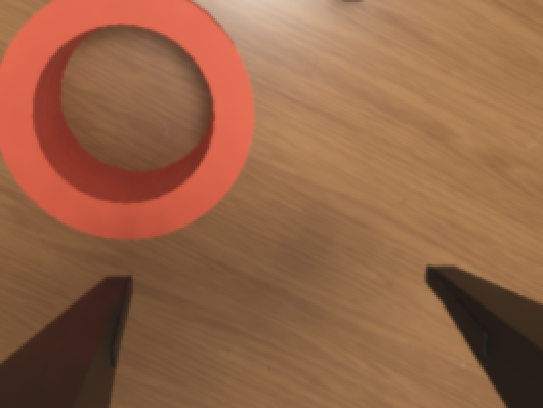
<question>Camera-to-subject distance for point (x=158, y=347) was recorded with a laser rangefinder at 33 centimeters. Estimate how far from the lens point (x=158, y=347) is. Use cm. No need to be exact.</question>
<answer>33 centimeters.</answer>
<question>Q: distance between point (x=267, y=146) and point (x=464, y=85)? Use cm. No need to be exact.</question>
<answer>Roughly 10 centimeters.</answer>
